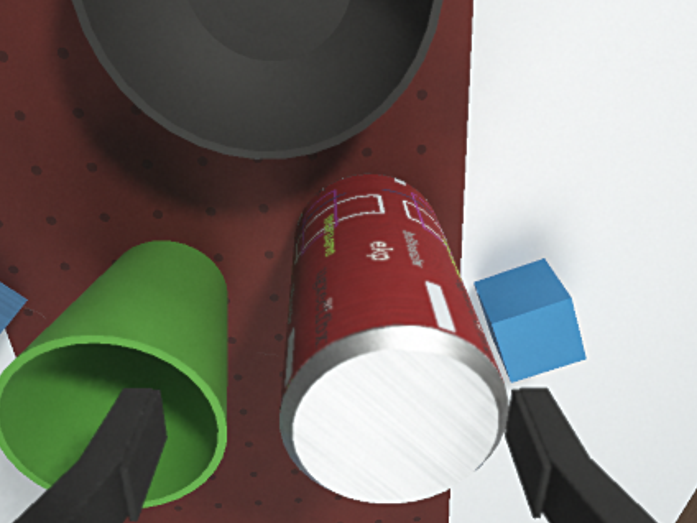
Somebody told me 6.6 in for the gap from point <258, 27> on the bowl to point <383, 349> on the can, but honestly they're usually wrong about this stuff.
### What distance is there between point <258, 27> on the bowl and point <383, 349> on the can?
5.5 in

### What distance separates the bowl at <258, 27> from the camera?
9 in

